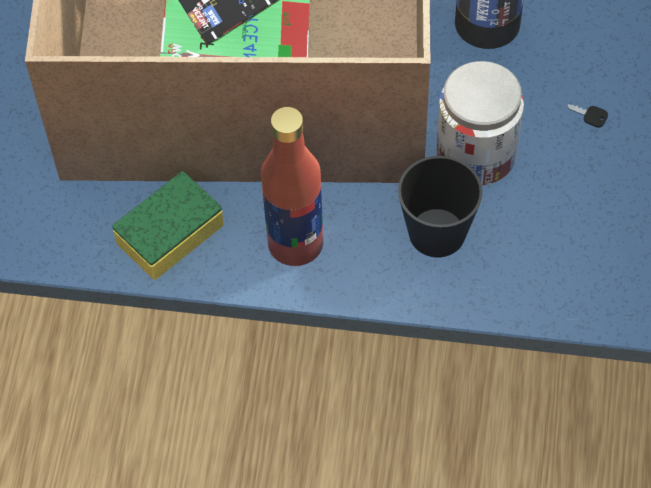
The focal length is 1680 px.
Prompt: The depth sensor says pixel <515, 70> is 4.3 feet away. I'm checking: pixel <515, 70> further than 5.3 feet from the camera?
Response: no

